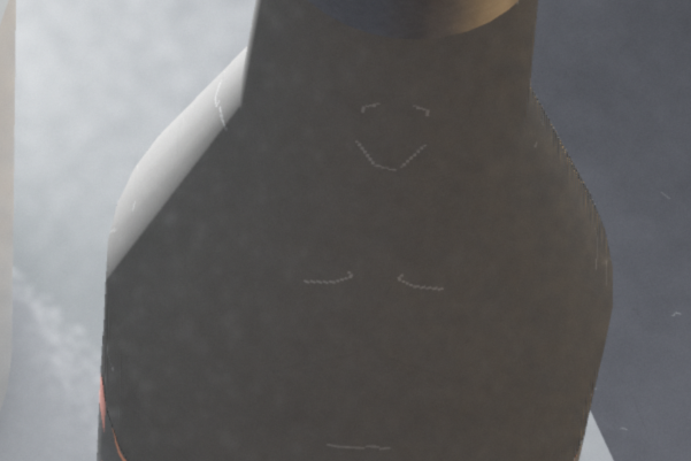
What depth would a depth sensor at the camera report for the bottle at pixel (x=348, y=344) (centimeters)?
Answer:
55.3 centimetres
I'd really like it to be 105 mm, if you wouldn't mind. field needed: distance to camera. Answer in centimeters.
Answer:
55.3 centimetres
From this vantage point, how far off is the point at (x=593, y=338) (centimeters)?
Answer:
57.7 centimetres
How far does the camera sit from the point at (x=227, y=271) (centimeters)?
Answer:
55.5 centimetres
